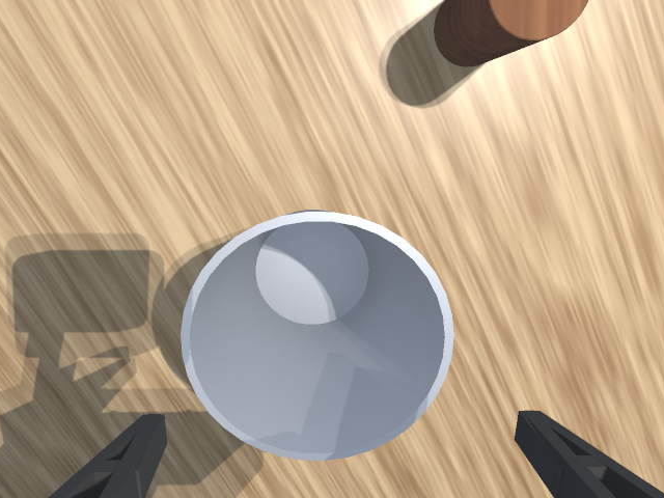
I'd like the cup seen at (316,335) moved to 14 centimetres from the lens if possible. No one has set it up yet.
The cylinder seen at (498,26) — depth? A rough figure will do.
~15 centimetres
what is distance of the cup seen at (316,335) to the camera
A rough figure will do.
~22 centimetres
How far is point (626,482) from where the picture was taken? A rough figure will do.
~9 centimetres
